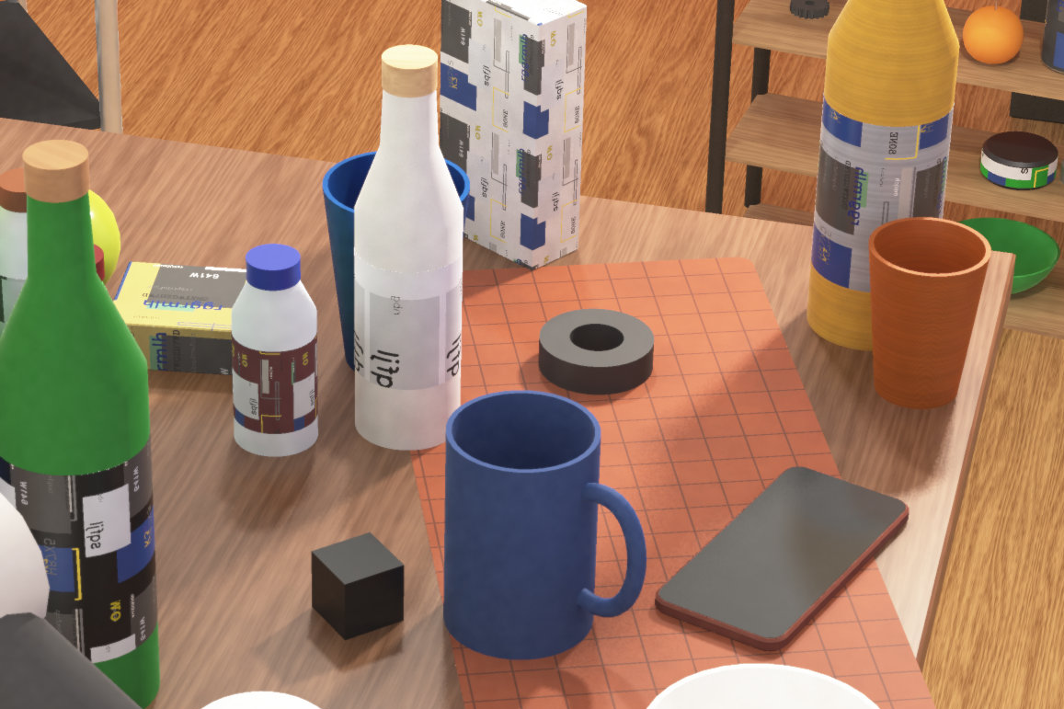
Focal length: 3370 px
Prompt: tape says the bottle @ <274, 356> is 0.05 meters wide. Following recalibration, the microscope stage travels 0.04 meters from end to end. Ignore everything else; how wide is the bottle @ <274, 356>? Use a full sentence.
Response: Measured across, the bottle @ <274, 356> comes to 0.05 meters.

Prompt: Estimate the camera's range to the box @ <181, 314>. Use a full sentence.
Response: The box @ <181, 314> has a depth from the camera of 2.1 meters.

